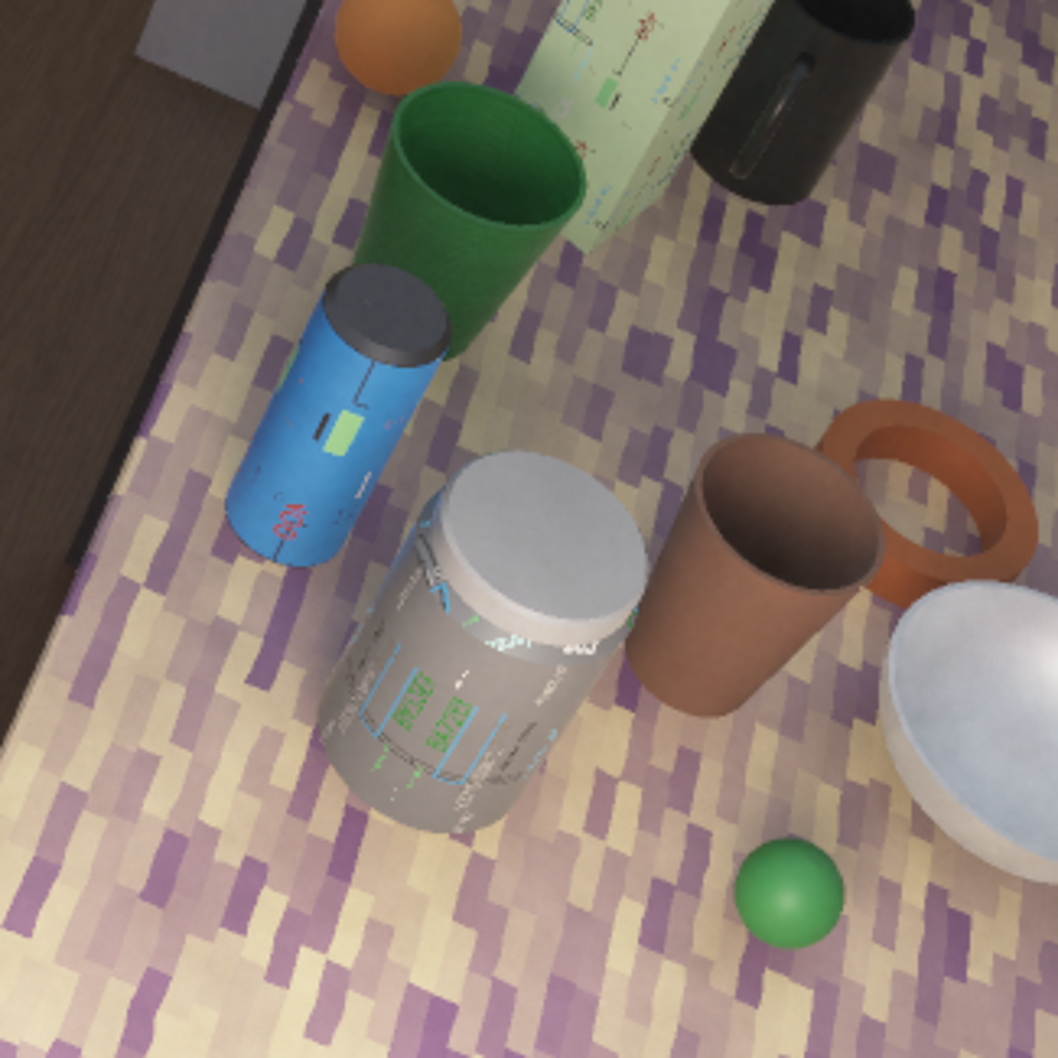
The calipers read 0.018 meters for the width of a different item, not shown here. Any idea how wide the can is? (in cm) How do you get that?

Depth ≈ 114.8 cm
Edges: (276, 385), (396, 445)
Apparent span = √((396 - 276)² + (445 - 385)²) = 134 px
Focal length ≈ 2940 px
Real span = depth × apparent span / focal length = 114.8 × 134 / 2940 = 5.2 cm
